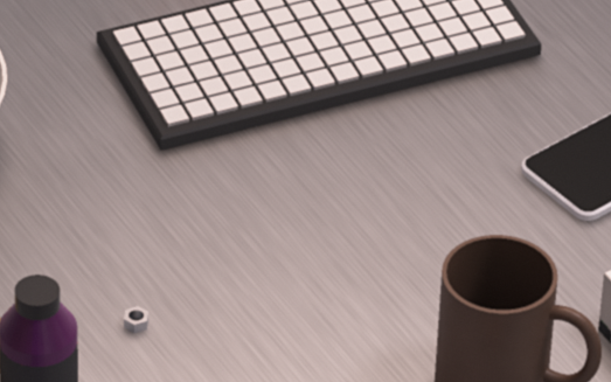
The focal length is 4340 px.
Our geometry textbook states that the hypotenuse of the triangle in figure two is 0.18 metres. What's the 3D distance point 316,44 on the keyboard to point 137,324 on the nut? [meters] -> 0.32
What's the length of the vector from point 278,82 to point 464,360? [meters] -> 0.35
